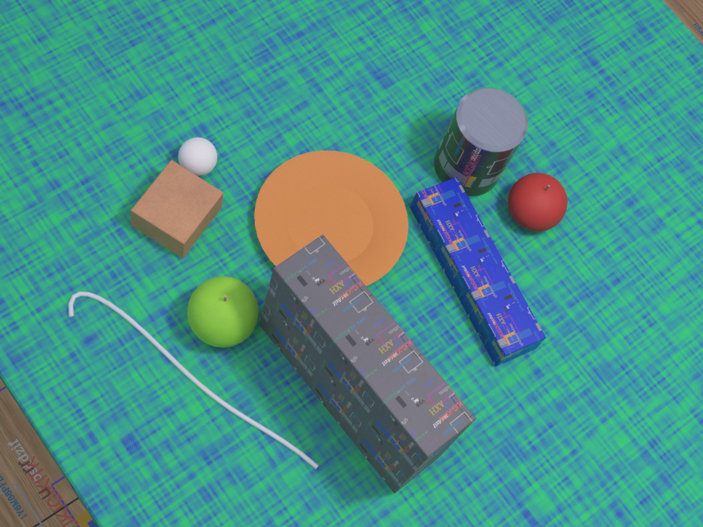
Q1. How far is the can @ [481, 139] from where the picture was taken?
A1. roughly 1162 mm

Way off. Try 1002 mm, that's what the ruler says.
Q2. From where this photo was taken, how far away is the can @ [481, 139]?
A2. 1002 mm

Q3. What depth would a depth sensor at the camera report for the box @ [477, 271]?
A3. roughly 1023 mm

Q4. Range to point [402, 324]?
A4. roughly 1028 mm

